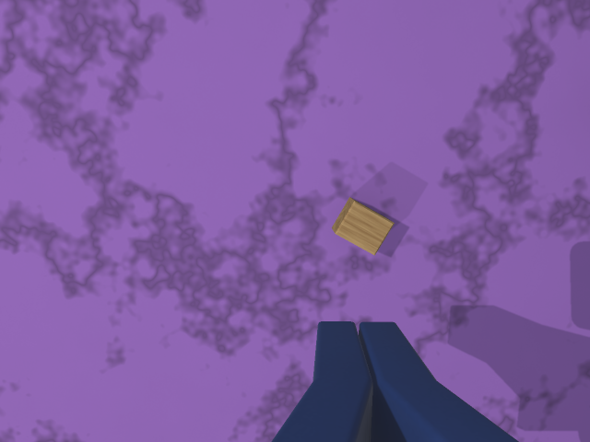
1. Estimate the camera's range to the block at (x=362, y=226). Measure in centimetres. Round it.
Approx. 17 cm
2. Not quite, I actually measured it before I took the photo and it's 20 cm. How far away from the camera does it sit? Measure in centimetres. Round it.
20 cm
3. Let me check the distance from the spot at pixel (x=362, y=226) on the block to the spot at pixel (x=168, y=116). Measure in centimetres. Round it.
Approx. 11 cm
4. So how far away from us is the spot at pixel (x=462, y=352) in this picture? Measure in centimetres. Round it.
Approx. 23 cm
